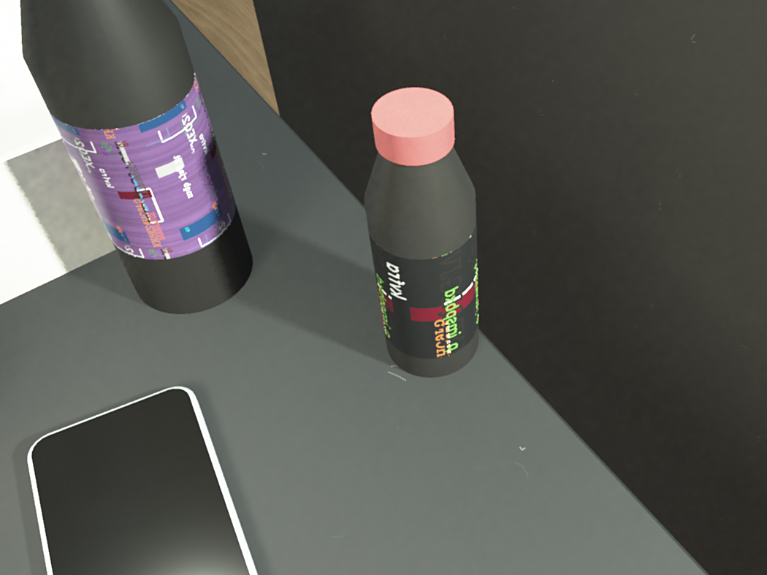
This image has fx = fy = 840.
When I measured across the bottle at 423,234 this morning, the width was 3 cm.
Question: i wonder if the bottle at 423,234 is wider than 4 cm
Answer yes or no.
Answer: No.

